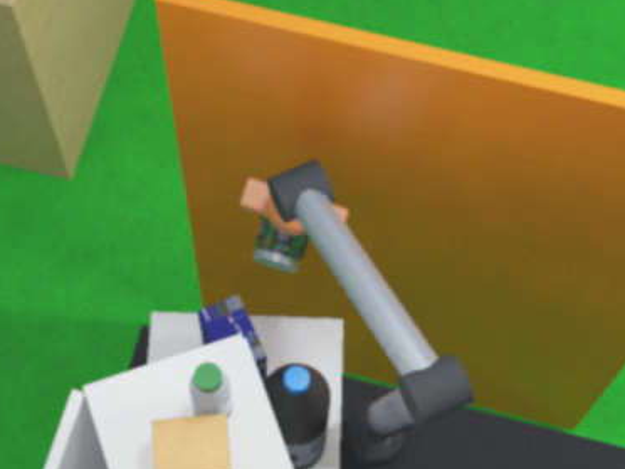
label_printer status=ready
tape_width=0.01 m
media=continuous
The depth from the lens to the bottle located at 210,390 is 1.4 m.
